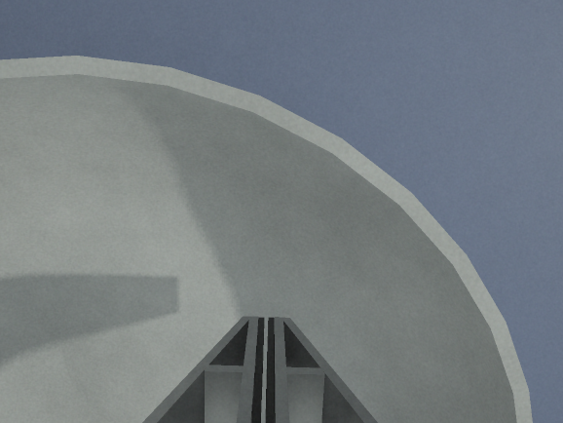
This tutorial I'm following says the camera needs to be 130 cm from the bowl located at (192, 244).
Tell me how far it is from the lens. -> 14.9 cm
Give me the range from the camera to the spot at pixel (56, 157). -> 12.4 cm
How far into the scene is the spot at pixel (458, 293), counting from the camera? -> 9.9 cm
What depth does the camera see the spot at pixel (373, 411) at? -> 14.7 cm
